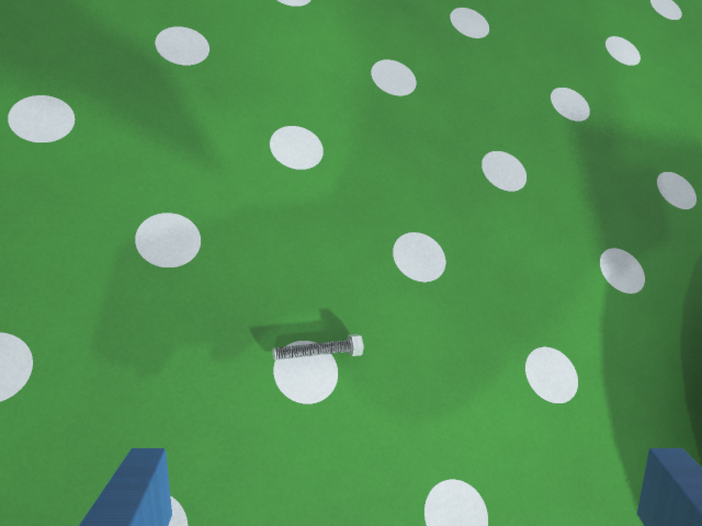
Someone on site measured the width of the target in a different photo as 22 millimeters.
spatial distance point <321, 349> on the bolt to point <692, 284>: 123 millimeters.
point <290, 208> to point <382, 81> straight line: 60 millimeters.
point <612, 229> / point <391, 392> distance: 95 millimeters.
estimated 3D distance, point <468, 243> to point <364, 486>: 74 millimeters.
